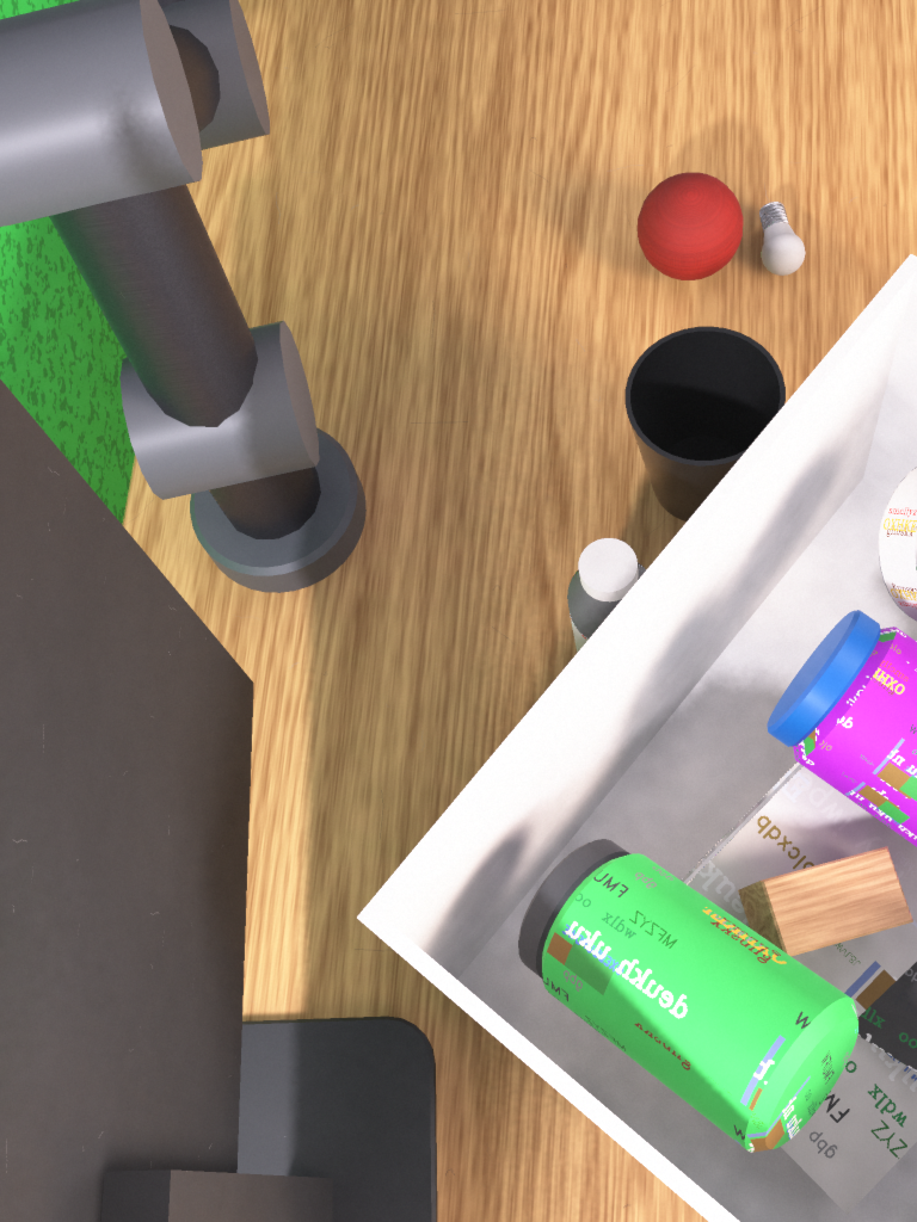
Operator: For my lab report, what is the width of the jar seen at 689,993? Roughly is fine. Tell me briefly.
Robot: About 8 centimetres across.
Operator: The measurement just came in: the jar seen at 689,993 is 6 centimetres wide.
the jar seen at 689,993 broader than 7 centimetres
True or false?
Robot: false
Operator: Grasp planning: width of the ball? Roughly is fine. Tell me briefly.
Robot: 5 centimetres
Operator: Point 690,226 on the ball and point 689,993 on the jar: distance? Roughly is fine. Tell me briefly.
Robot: It comes to 39 centimetres.
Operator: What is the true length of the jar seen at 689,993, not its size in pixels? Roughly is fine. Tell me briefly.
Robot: 12 centimetres end to end.
